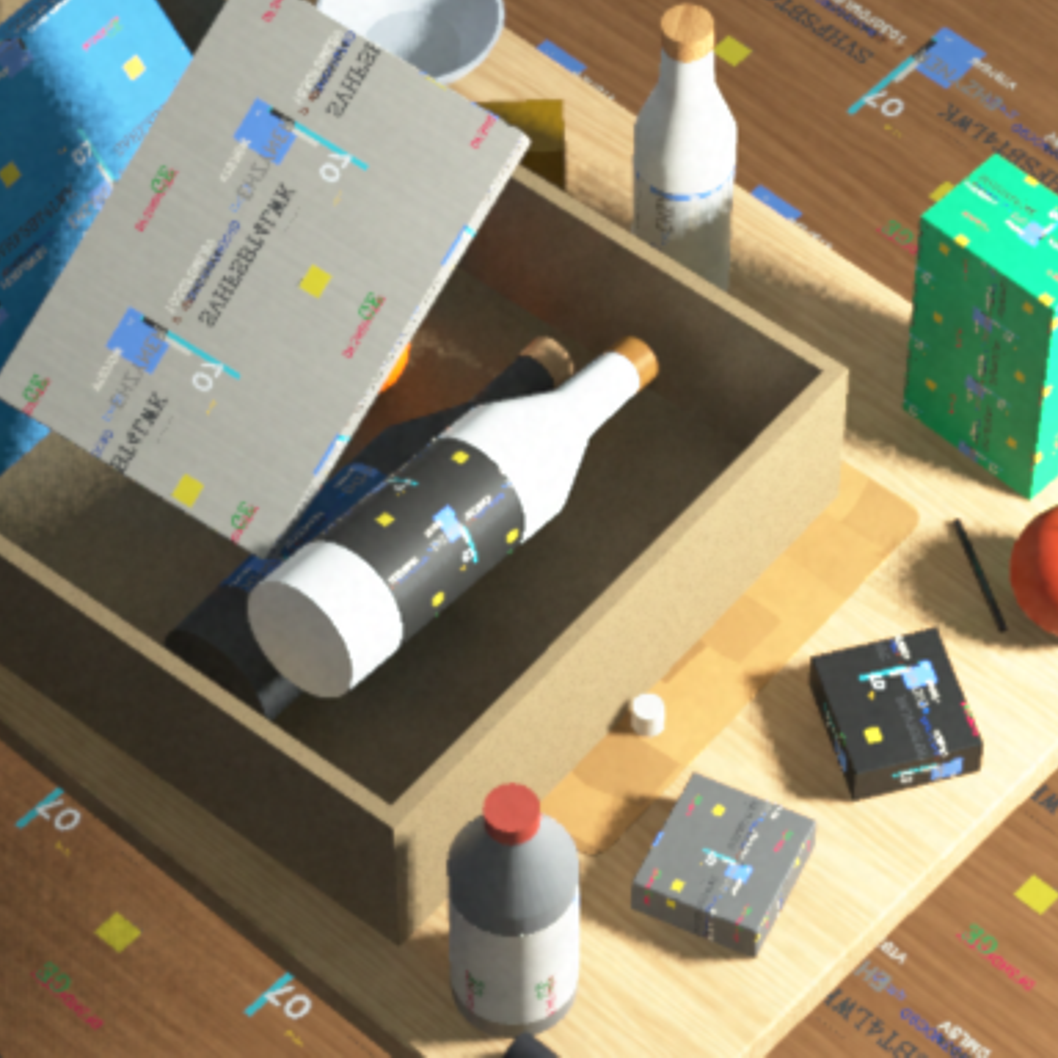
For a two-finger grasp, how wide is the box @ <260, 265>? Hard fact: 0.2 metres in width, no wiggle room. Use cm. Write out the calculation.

Actual size = 20.0 cm (given)
Answer: 20.0 cm
